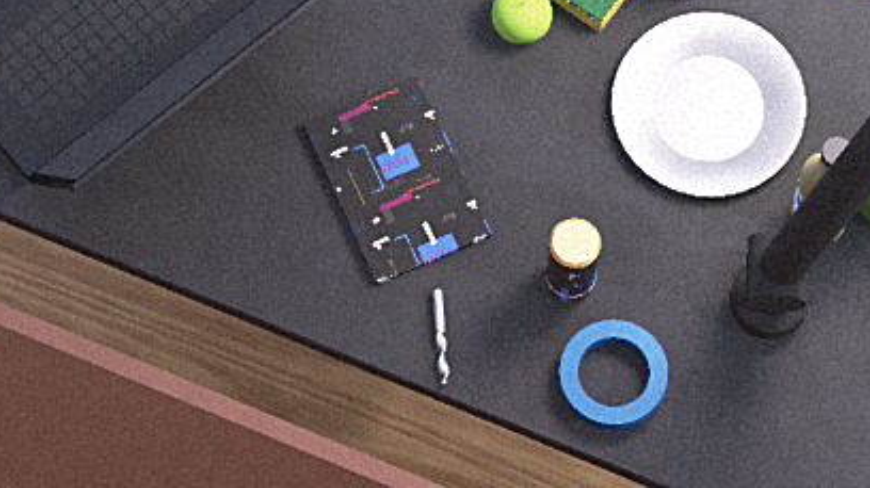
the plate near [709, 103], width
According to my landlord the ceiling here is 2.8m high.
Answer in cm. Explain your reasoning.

Depth ≈ 535.3 cm
Edges: (641, 38), (776, 172)
Size in pixels = sqrt((776 - 641)^2 + (172 - 38)^2) = 190 px
Focal length ≈ 5020 px
Actual size = depth * size in pixels / focal length = 535.3 * 190 / 5020 = 20.3 cm
